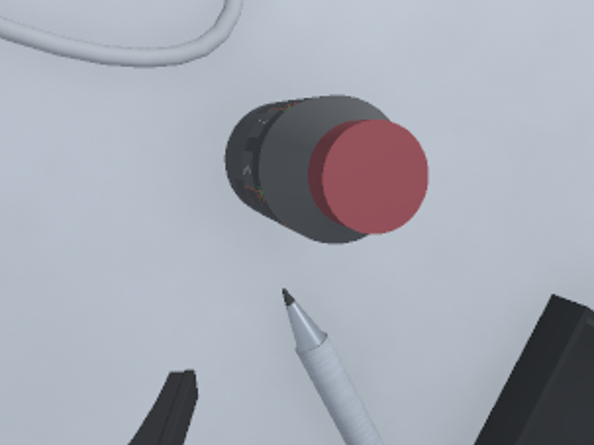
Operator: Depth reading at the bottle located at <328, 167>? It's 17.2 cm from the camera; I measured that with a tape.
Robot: 17.2 cm
